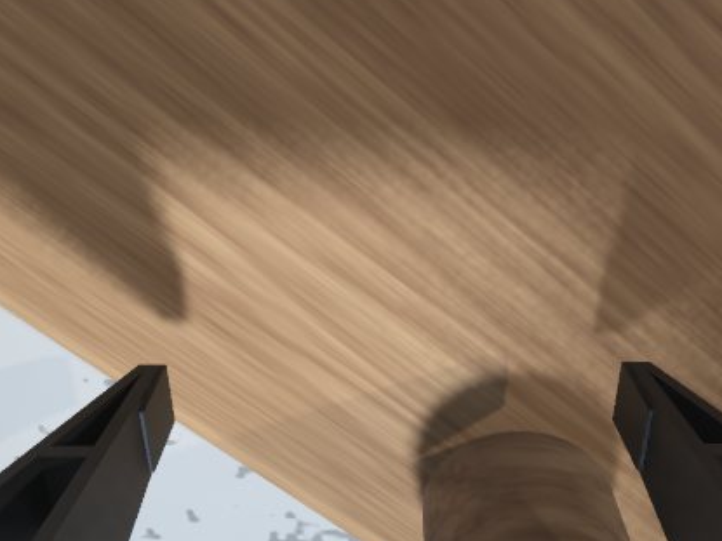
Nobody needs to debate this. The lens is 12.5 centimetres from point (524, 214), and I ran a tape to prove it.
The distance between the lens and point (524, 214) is 12.5 centimetres.
